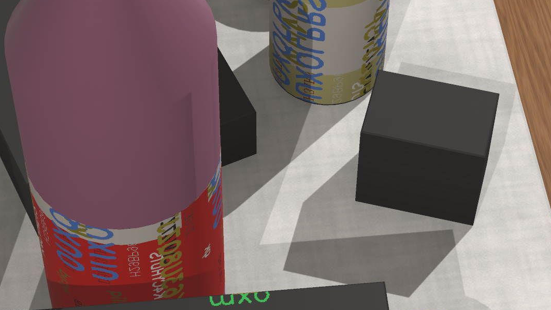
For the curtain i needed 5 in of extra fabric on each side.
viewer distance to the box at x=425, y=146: 36 in
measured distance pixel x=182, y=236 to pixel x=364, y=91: 9.5 in
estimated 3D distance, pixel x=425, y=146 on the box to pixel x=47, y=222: 8.6 in
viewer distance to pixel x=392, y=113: 36.4 in
